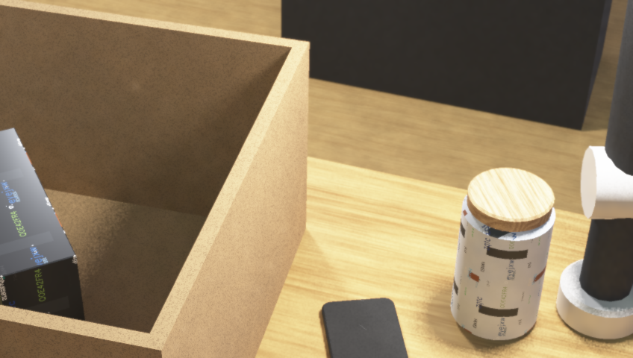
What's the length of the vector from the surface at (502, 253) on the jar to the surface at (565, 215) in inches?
9.4 inches
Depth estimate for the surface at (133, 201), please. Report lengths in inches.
49.9 inches
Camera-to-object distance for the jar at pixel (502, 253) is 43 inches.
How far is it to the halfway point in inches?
21.5 inches
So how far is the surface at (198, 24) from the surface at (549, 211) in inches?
80.4 inches
